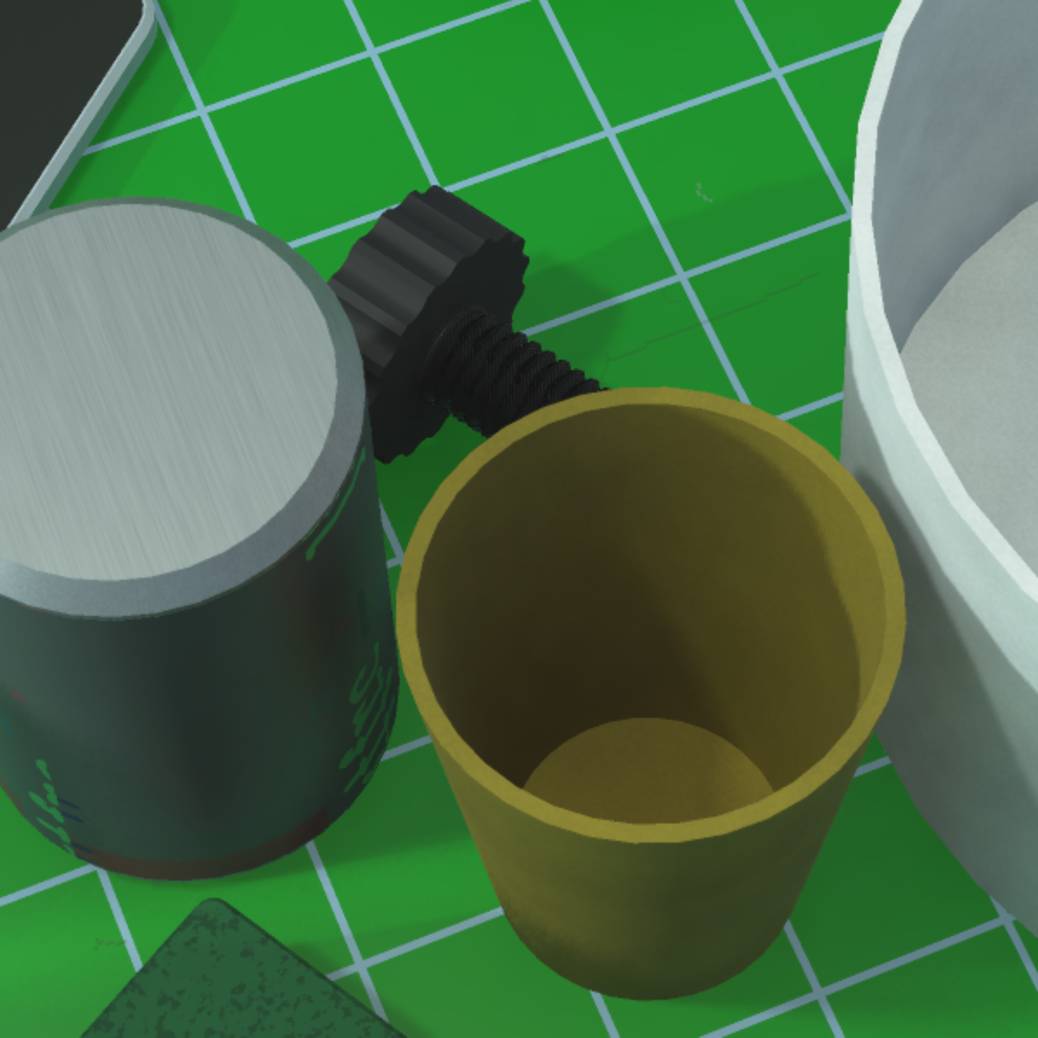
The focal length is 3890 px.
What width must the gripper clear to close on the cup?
2.9 inches
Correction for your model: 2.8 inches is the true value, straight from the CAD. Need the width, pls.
2.8 inches
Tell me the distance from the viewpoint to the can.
21.7 inches
